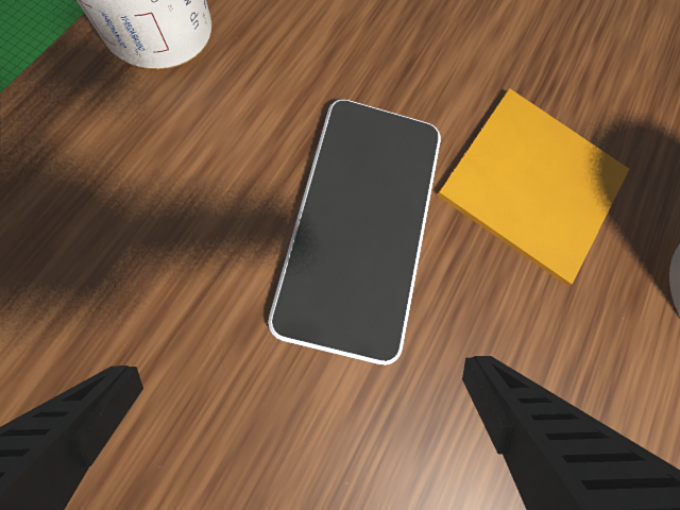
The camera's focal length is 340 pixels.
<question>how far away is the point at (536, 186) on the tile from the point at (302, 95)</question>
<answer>161 millimeters</answer>
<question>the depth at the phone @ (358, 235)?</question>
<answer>193 millimeters</answer>
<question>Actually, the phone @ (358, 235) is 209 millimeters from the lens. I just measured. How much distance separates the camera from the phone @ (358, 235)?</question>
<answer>209 millimeters</answer>
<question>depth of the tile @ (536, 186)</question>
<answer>236 millimeters</answer>
